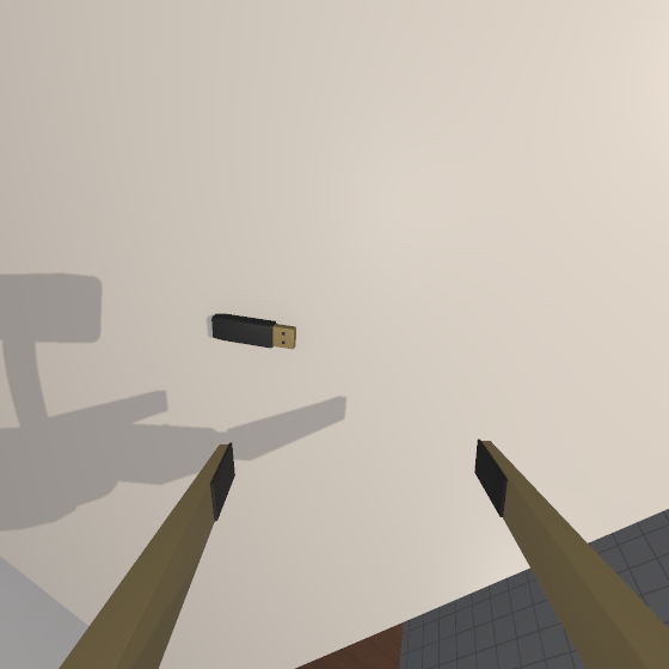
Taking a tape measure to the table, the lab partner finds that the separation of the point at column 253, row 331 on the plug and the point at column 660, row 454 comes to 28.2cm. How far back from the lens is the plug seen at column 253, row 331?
28.4cm
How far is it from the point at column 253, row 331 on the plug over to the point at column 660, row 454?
28.2cm
